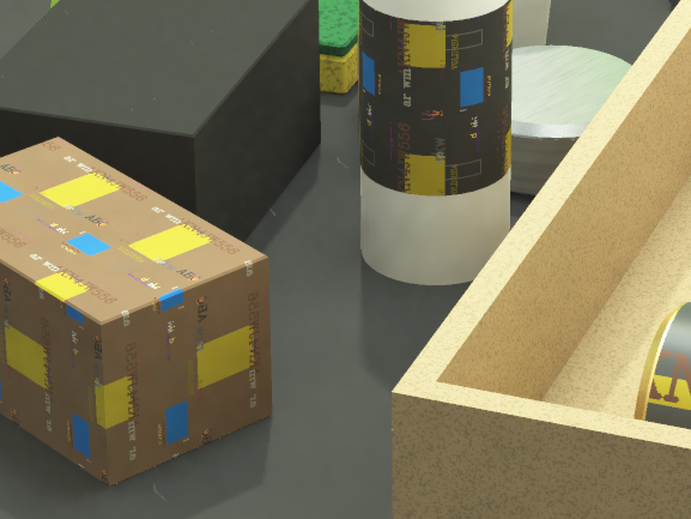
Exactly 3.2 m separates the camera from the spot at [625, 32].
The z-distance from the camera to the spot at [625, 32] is 3.2 m.
